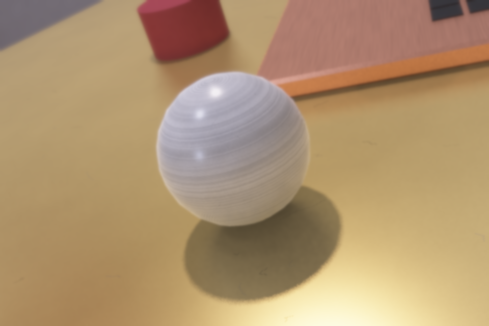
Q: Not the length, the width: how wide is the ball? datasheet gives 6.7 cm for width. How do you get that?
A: Actual size ≈ 6.7 cm (given)
So the width is 6.7 cm.
